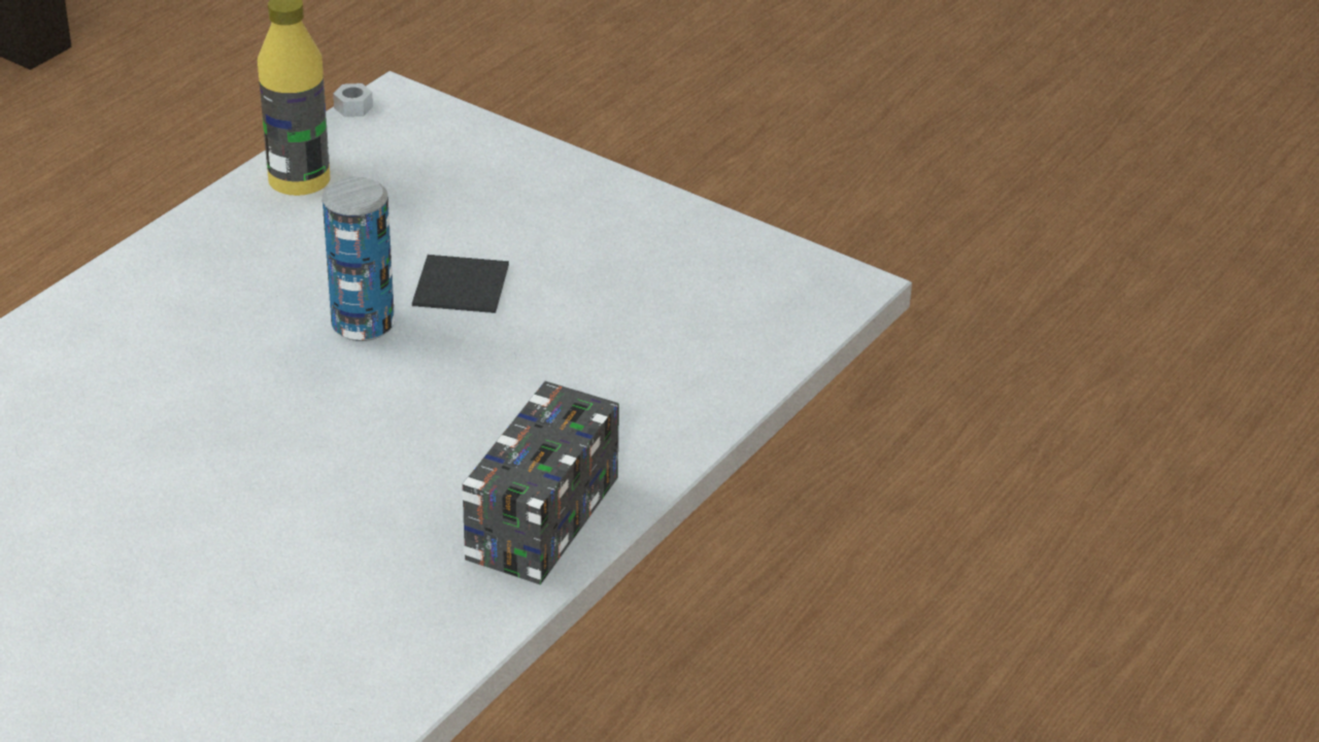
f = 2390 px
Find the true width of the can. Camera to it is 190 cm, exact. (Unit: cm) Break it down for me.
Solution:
Depth = 190.0 cm (given)
Opposite edges: (326, 260), (390, 256)
Span in pixels = √((390 − 326)² + (260 − 256)²) = 64 px
Real span = depth × span in pixels / focal length = 190.0 × 64 / 2390 = 5.1 cm
